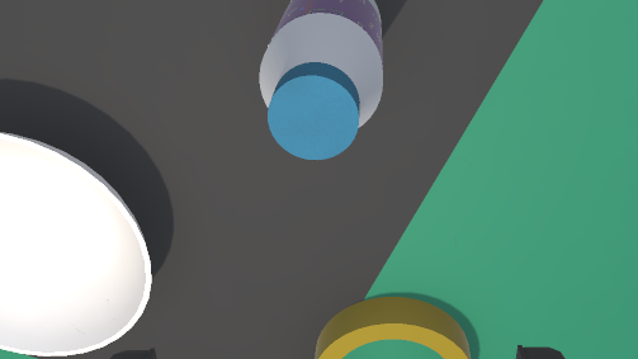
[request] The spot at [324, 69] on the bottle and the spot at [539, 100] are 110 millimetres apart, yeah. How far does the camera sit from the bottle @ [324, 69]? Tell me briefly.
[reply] That's 145 millimetres.
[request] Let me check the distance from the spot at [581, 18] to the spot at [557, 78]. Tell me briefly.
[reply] It comes to 22 millimetres.
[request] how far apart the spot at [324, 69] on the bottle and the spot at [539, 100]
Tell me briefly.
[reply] According to the information above, 110 millimetres.
